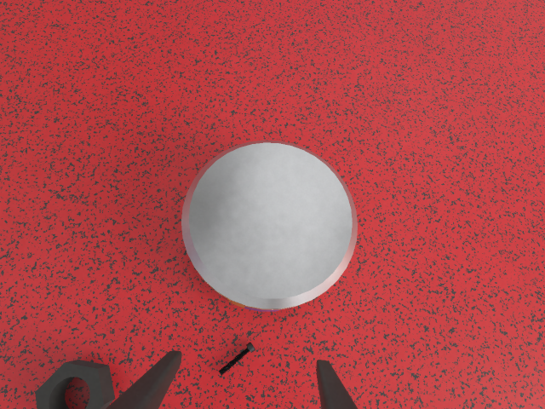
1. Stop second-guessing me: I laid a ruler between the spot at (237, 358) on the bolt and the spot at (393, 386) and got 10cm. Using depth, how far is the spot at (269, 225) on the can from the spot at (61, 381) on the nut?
About 14.1cm.
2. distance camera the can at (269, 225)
About 18.8cm.
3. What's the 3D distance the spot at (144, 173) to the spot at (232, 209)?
About 9cm.
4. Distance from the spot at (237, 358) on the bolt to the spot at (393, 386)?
10cm.
